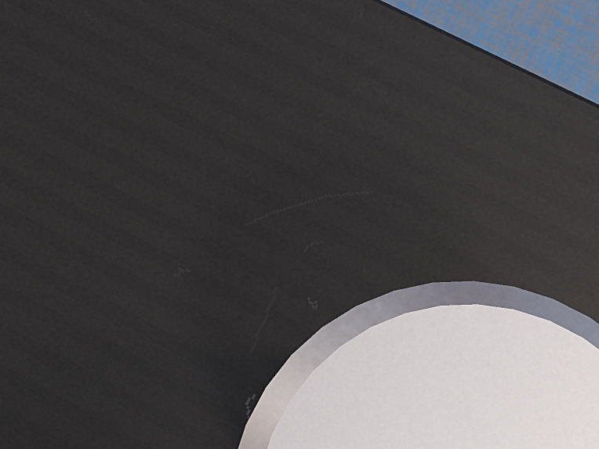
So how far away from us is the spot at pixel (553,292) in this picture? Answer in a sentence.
Seen from the camera, the spot at pixel (553,292) lies at a depth of 274 mm.
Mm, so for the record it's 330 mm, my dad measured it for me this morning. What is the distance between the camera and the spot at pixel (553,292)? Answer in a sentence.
The range from the camera to the spot at pixel (553,292) is 330 mm.
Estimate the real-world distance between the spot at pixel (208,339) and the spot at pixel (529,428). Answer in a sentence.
Between the spot at pixel (208,339) and the spot at pixel (529,428), the distance is 165 mm.
